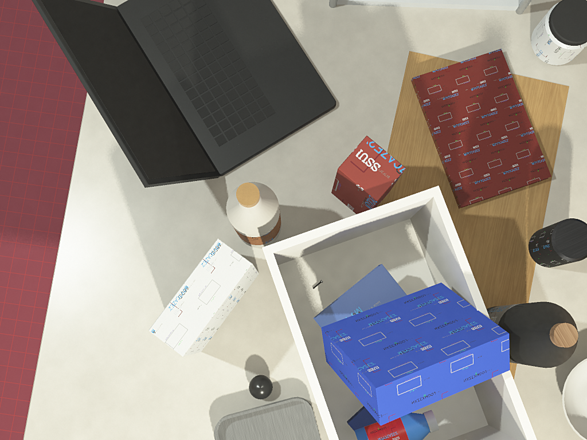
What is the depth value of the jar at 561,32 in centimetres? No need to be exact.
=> Approximately 121 cm.
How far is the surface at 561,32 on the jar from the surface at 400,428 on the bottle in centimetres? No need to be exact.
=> Approximately 67 cm.
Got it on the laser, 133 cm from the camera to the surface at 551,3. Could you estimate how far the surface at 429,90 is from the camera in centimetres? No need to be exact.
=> Approximately 129 cm.
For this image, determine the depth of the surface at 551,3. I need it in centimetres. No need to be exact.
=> 133 cm.
